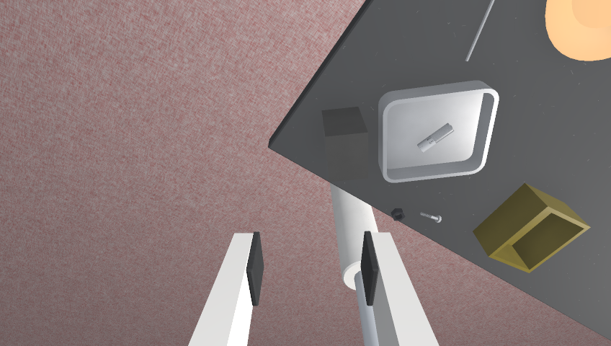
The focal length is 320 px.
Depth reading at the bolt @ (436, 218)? 0.544 meters
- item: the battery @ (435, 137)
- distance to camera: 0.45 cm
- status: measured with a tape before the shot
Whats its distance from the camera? It looks closer to 0.449 meters, so I'd double-check that 0.45 cm.
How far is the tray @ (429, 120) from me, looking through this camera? 0.448 meters
